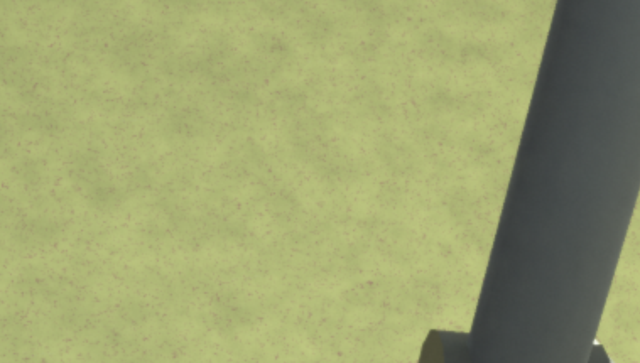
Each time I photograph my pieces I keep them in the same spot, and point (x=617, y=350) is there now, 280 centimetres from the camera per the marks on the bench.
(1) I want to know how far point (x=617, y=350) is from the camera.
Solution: The distance between the lens and point (x=617, y=350) is 280 centimetres.
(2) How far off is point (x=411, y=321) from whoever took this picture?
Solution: Seen from the camera, point (x=411, y=321) lies at a depth of 277 centimetres.
